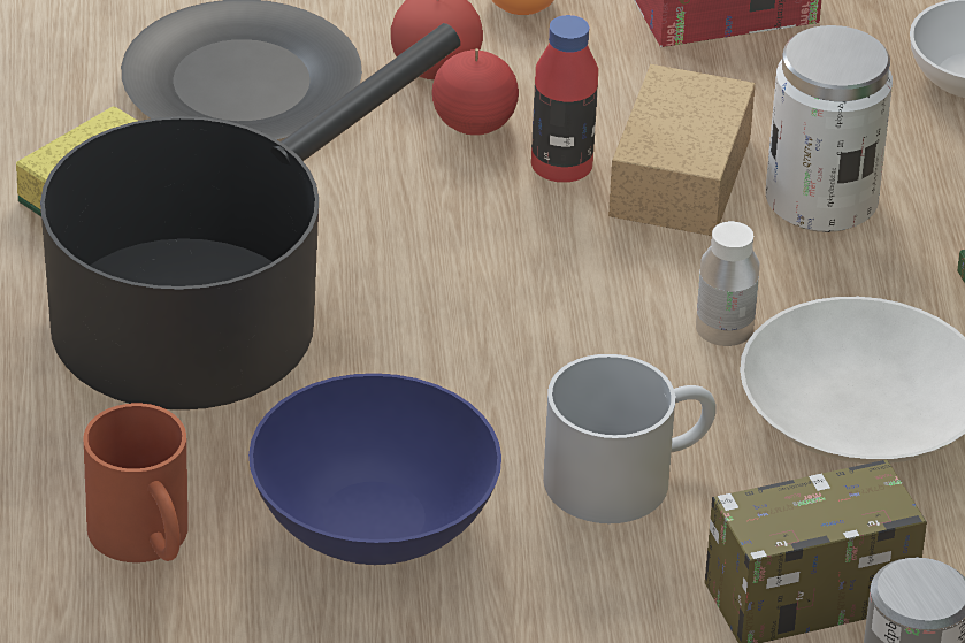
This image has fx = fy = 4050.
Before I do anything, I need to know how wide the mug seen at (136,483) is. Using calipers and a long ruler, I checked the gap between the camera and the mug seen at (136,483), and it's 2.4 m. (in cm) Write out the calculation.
Distance ~ 240.0 cm (from the question)
Opposite edges: (86, 485), (187, 481)
Size in pixels = sqrt((187 - 86)**2 + (485 - 481)**2) = 101 px
True size = distance * size in pixels / focal length = 240.0 * 101 / 4050 = 6.0 cm
